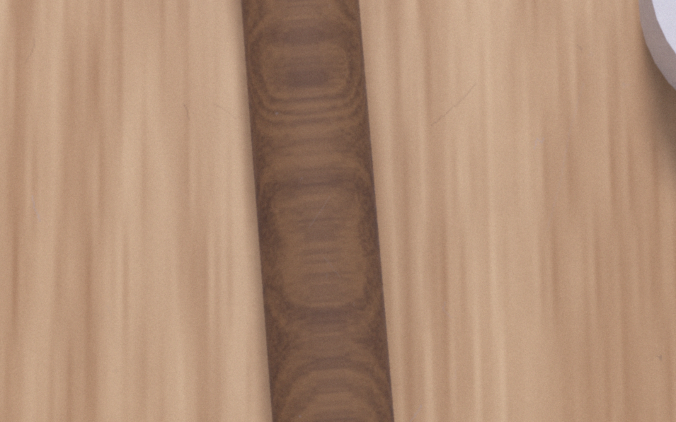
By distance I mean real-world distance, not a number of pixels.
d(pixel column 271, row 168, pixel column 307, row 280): 25 mm
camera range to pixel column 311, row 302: 510 mm
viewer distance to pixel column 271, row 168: 519 mm
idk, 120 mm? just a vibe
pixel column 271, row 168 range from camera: 519 mm
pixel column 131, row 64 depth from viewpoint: 546 mm
